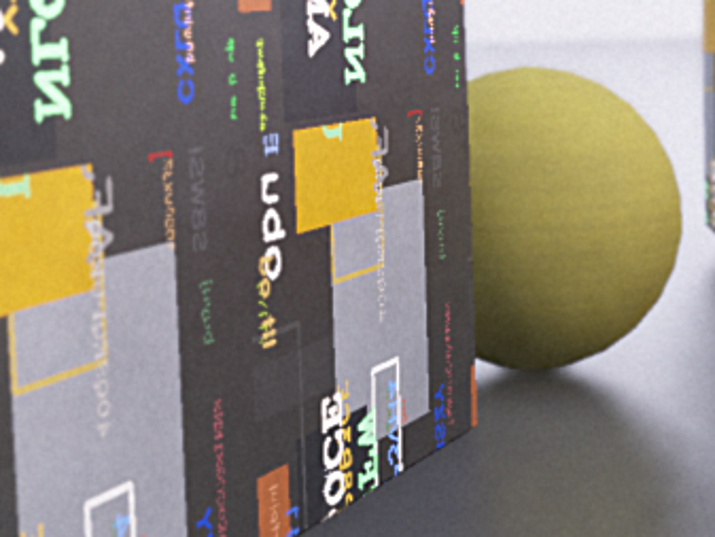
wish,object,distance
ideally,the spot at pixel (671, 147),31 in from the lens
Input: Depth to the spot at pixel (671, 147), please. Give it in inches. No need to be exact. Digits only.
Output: 27
